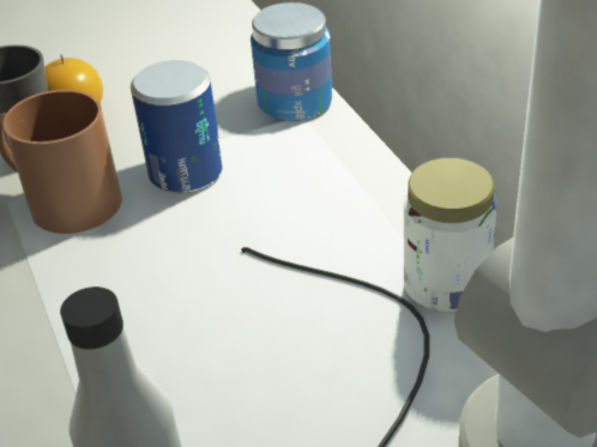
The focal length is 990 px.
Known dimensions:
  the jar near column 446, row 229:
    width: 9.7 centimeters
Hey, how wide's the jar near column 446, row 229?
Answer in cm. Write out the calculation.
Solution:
Actual size = 9.7 cm (as stated)
Answer: 9.7 cm
